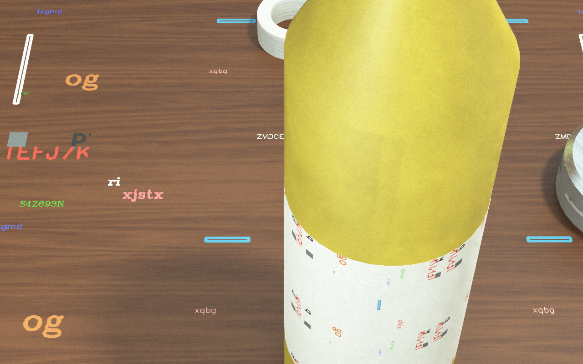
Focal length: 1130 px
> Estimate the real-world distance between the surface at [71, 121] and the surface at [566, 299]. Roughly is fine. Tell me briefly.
I'd say 32 centimetres.
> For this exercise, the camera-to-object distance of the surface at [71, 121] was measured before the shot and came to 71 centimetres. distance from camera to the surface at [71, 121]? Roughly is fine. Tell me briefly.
71 centimetres from the camera.
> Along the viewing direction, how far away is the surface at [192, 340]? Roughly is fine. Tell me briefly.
Depth: 61 centimetres.
